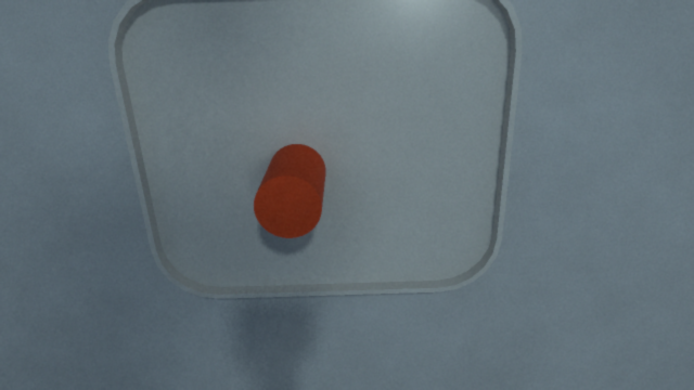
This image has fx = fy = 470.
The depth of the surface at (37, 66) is 254 mm.
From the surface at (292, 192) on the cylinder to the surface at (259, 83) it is 70 mm.
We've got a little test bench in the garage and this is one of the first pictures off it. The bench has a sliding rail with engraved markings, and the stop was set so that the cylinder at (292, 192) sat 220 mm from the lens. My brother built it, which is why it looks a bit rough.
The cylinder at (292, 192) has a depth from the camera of 220 mm.
